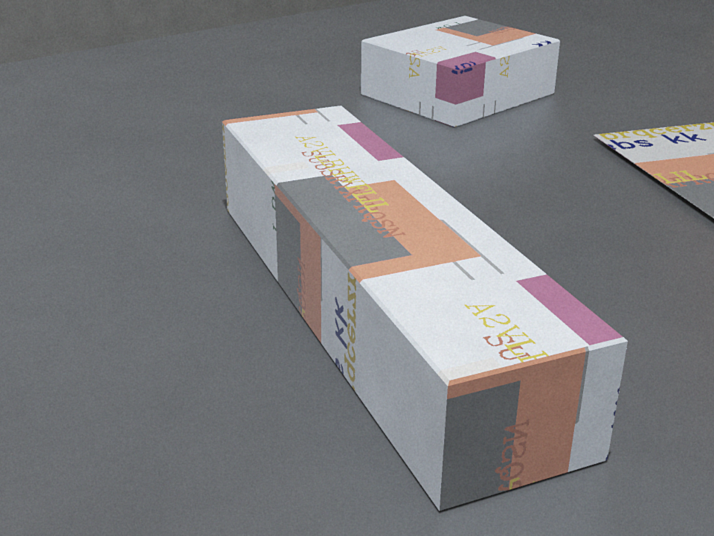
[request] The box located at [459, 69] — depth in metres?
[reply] 0.436
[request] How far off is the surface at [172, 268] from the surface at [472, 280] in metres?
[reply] 0.123
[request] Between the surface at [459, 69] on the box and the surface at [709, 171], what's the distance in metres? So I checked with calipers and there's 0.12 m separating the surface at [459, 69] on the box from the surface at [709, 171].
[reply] 0.12
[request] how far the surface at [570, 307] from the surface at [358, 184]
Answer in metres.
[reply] 0.091
